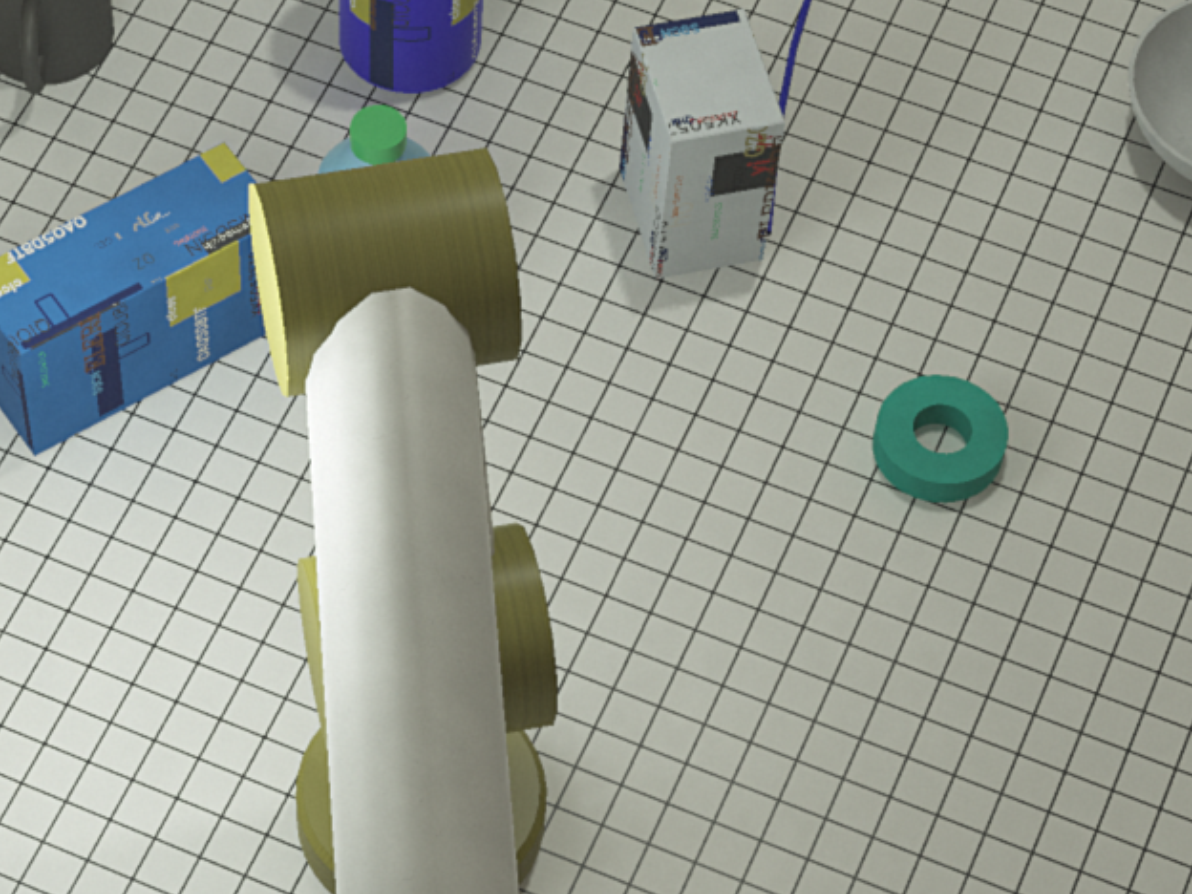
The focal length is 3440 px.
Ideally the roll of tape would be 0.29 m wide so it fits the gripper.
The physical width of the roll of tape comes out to 0.07 m.
